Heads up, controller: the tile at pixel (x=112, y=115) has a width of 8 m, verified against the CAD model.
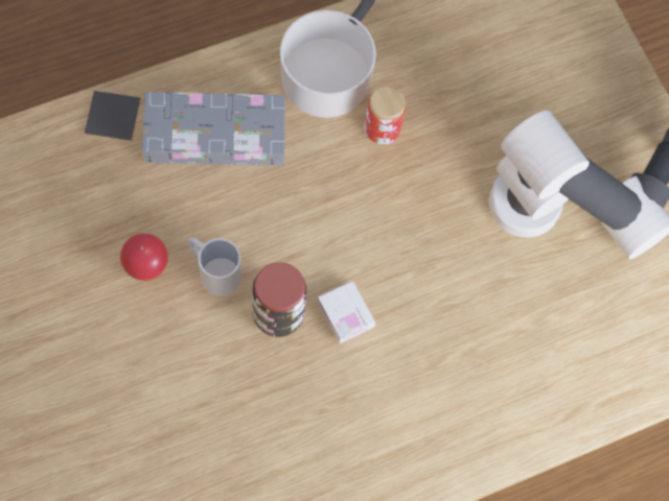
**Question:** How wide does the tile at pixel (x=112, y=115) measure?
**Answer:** I think there's been a mix-up: it looks like 0.09 m, not 8 m.

